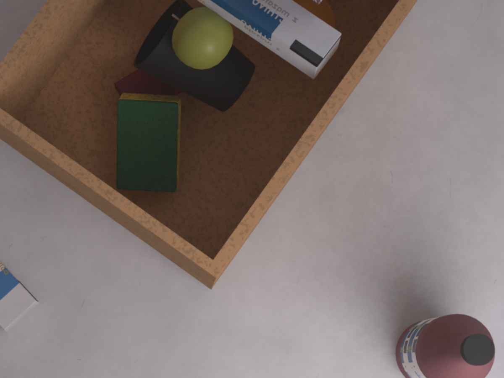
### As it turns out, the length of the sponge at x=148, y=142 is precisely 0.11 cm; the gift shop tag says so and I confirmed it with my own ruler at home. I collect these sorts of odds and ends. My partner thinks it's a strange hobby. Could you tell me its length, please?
That 0.11 cm doesn't fit this picture. I'd estimate 0.11 metres.

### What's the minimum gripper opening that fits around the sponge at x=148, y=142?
0.07 metres

